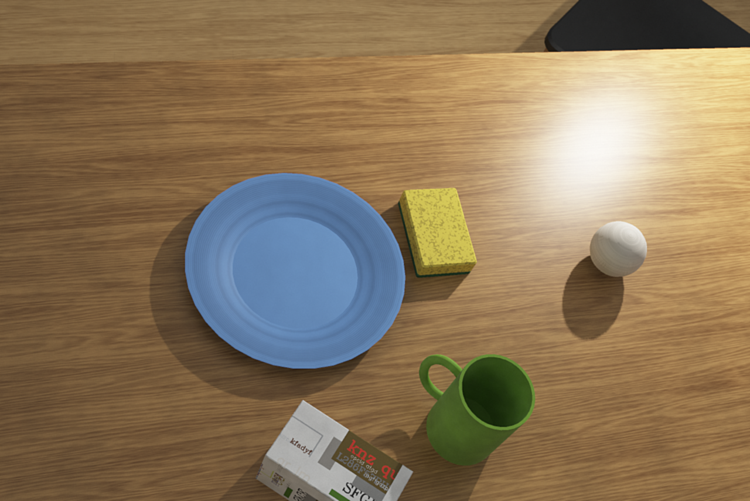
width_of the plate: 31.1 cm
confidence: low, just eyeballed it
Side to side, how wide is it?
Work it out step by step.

Distance ≈ 100.5 cm
Edges: (185, 270), (404, 270)
Apparent span = 404 − 185 = 219 px
Focal length ≈ 910 px
Physical span = distance × apparent span ÷ focal length = 100.5 × 219 ÷ 910 = 24.2 cm
